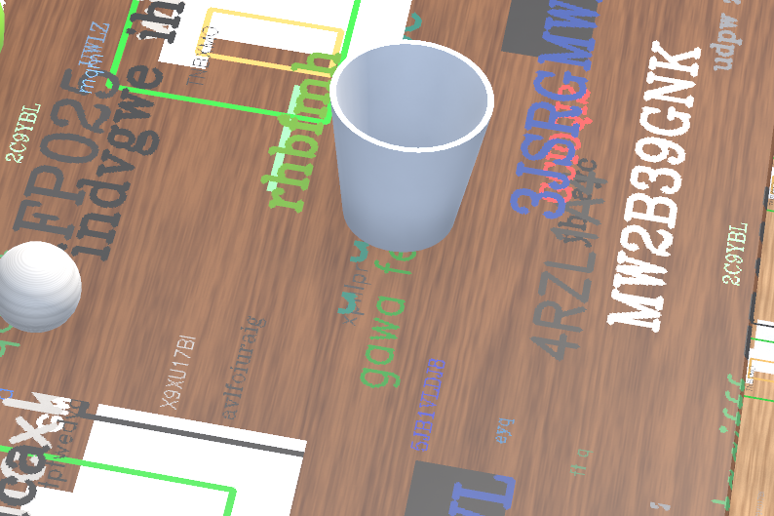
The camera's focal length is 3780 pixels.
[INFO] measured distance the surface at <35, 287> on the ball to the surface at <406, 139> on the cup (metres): 0.22
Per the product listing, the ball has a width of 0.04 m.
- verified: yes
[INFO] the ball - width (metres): 0.04
